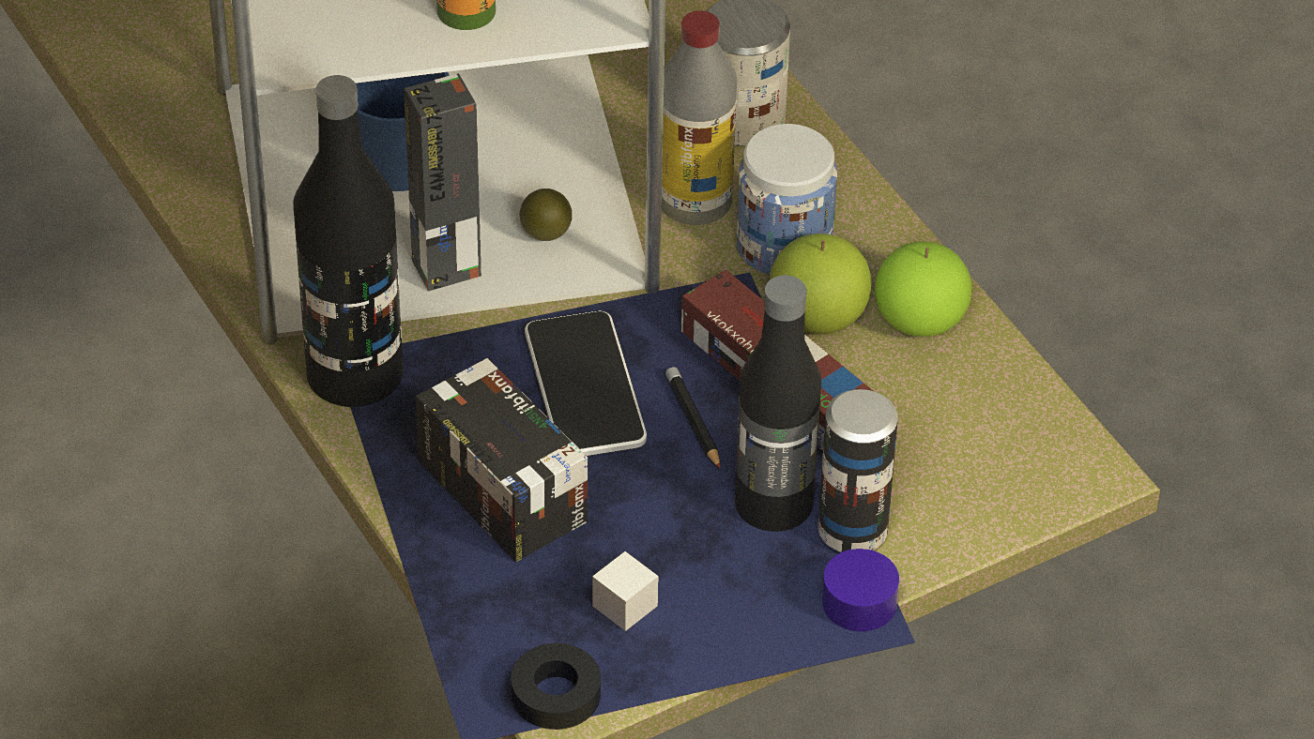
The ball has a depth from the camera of 3.02 m.
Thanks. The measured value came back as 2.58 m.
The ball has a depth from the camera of 2.58 m.
